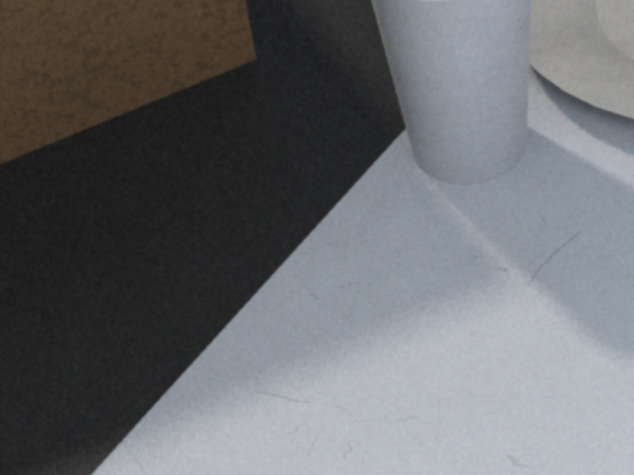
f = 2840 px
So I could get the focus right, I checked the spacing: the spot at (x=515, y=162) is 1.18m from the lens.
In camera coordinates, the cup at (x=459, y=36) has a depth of 1.11m.
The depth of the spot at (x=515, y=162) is 1.18m.
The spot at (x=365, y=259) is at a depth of 1.15m.
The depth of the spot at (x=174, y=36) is 1.22m.
